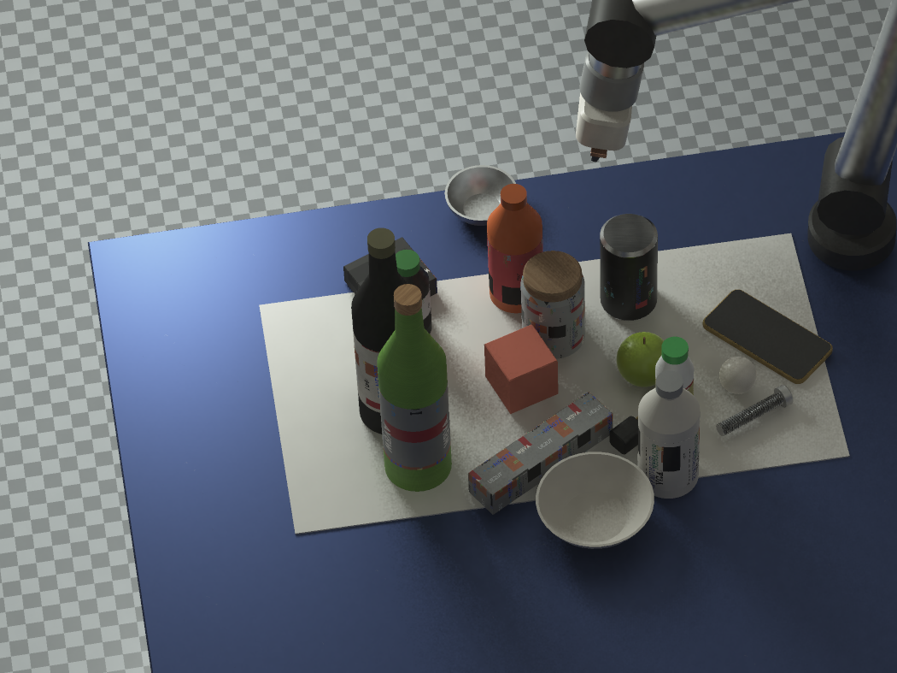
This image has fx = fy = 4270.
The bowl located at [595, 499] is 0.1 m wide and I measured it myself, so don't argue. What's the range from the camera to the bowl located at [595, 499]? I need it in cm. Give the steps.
Physical size = 10.0 cm (from the question)
Opposite edges: (558, 462), (632, 536)
Size in pixels = √((632 - 558)² + (536 - 462)²) = 105 px
Distance = focal length · physical size / size in pixels = 4270 · 10.0 / 105 = 406.7 cm
